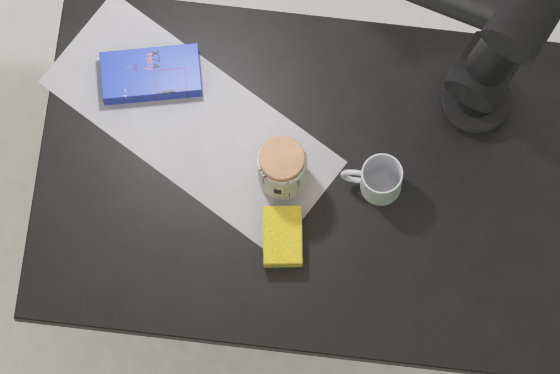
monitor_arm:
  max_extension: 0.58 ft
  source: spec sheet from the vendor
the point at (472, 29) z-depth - 15.5 ft
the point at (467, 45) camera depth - 12.6 ft
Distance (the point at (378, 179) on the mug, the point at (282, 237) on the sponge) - 0.7 ft
